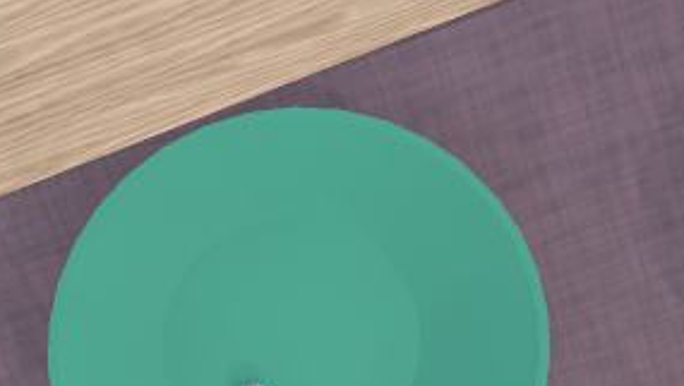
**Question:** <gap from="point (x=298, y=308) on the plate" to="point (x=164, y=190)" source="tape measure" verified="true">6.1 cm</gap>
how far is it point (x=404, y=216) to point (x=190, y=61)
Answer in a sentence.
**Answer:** I get 75.4 cm.

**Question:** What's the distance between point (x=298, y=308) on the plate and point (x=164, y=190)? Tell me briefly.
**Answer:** According to the information above, 6.1 cm.

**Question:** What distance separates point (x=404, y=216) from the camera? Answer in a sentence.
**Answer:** It's 25.3 cm away.

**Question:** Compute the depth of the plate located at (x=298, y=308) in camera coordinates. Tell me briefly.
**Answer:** 25.6 cm.

